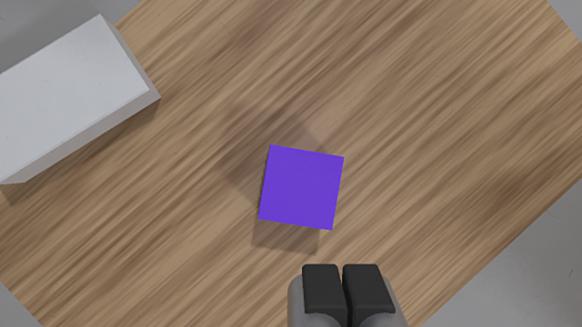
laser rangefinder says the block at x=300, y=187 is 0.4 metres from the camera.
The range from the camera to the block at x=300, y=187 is 0.4 metres.
